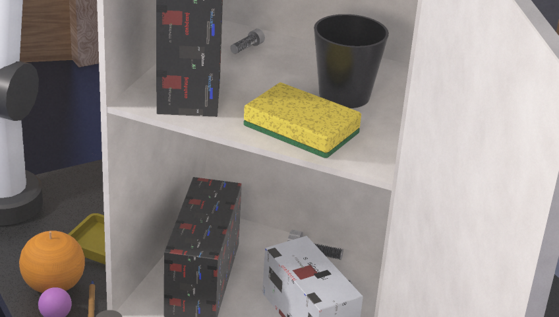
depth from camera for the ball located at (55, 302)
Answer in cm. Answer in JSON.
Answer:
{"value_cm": 131.4}
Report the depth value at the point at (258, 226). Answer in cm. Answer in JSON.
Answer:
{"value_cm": 151.4}
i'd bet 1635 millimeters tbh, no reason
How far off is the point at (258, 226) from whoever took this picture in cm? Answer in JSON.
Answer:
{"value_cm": 151.4}
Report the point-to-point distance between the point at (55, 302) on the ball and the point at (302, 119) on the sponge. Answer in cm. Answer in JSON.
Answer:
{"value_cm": 40.5}
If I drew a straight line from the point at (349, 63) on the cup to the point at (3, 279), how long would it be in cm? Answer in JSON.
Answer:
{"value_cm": 54.6}
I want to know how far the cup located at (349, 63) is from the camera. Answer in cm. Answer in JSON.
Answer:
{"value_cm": 117}
